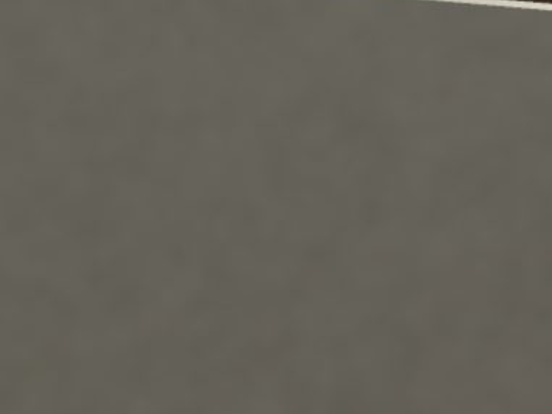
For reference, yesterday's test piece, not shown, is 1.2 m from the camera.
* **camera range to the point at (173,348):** 1.61 m.
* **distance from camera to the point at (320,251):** 1.66 m.
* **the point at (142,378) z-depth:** 1.61 m.
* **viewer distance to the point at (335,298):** 1.68 m.
